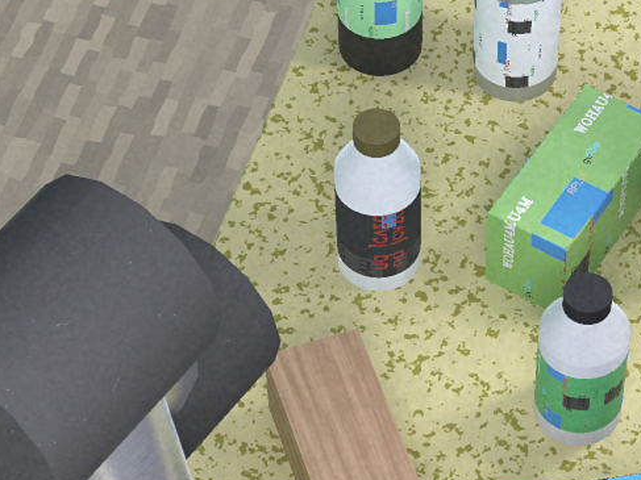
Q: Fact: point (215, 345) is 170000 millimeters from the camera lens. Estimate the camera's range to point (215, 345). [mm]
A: 170000 millimeters can't be right. It looks like about 1178 millimeters.
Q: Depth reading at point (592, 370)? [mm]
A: approx. 1553 millimeters
